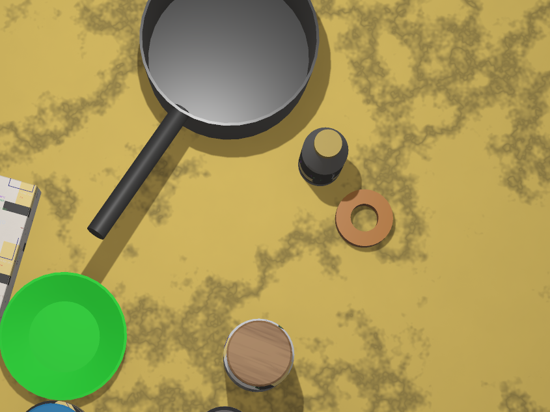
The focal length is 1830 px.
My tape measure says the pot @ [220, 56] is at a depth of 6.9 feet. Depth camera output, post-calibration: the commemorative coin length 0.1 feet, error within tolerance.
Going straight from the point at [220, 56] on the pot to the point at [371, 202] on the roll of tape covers 0.8 feet.
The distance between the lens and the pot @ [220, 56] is 6.9 feet.
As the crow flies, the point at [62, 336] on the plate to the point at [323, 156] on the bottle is 1.2 feet.
